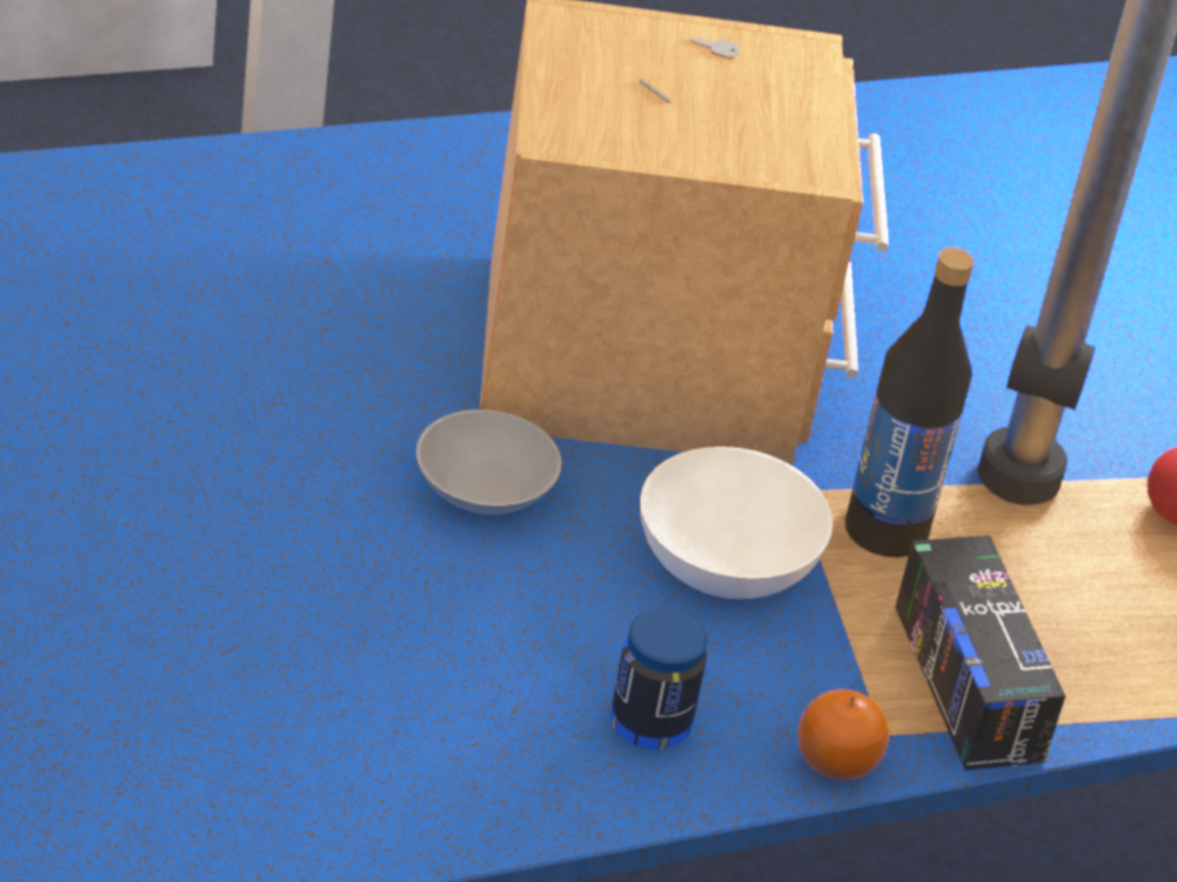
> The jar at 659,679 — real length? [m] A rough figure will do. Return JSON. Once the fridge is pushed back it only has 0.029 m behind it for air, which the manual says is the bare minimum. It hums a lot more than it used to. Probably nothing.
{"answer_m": 0.1}
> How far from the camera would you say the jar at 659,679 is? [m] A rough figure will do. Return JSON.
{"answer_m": 2.4}
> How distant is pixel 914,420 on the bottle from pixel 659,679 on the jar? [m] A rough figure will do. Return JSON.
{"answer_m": 0.3}
